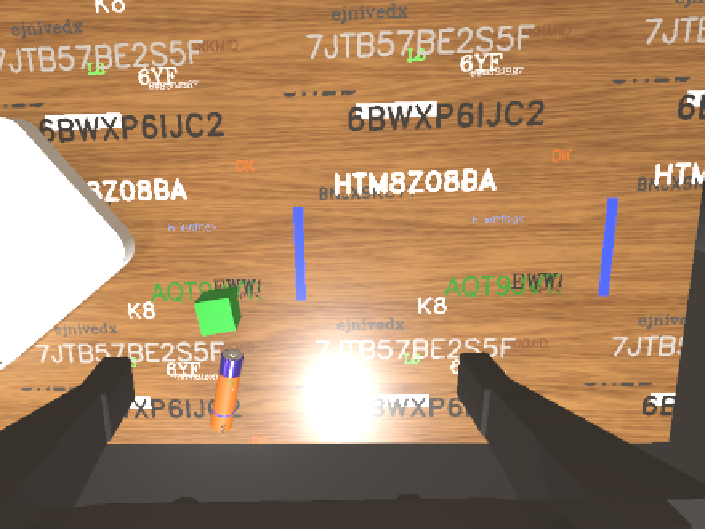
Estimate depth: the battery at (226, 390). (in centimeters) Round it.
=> About 34 cm.
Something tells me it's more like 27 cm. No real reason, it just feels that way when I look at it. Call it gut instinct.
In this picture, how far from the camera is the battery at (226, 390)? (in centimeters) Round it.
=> About 34 cm.
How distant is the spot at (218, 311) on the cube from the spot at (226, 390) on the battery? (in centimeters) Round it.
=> About 7 cm.
